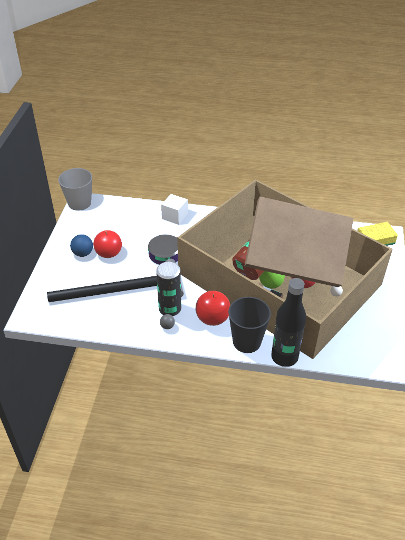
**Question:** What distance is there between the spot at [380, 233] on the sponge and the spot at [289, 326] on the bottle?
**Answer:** approx 1.6 ft

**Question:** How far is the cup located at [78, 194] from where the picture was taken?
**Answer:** About 5.5 ft from the camera.

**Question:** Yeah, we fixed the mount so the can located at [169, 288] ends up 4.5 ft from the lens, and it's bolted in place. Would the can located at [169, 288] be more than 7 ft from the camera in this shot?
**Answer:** No

